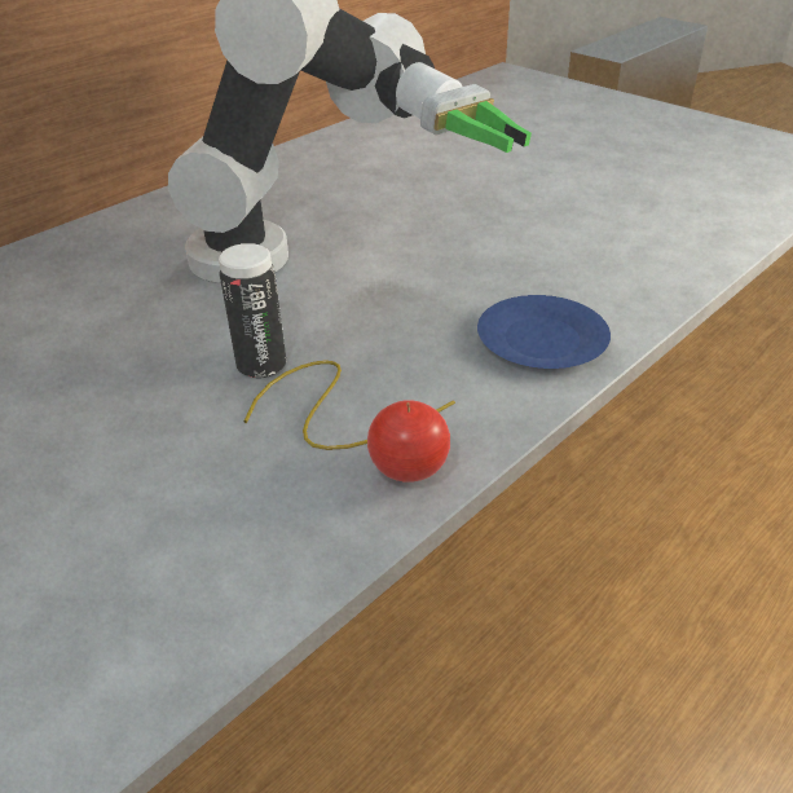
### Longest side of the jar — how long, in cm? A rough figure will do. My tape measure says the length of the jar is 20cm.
20cm.

